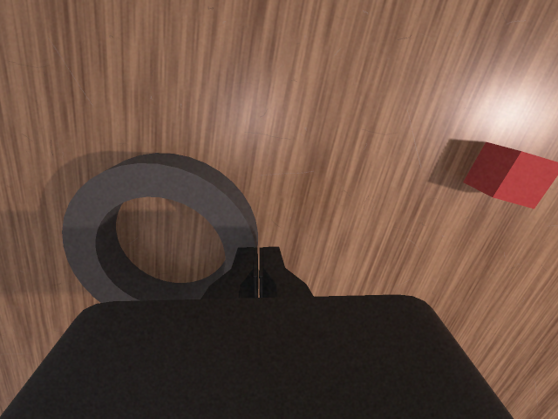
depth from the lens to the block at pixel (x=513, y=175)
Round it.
15cm.
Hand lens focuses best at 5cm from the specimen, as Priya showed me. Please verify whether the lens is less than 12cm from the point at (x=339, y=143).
No.
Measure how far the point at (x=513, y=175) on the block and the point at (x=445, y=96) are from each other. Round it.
5cm.
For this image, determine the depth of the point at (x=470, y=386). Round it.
8cm.
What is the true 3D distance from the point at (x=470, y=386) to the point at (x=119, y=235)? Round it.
19cm.
